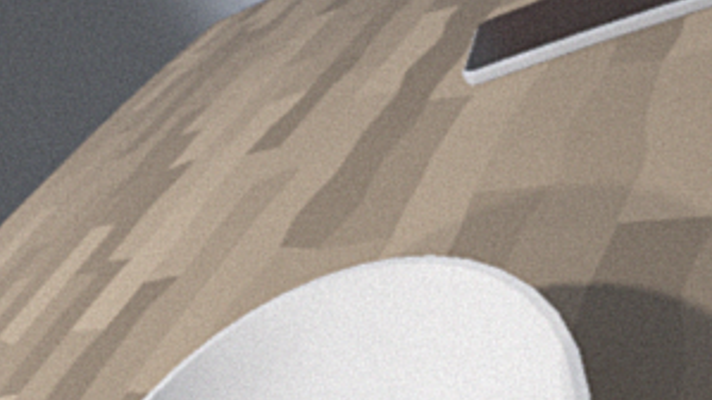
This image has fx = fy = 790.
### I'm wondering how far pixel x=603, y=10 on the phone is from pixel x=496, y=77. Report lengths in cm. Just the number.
6.6

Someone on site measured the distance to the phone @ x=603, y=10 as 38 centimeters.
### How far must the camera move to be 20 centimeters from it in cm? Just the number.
18

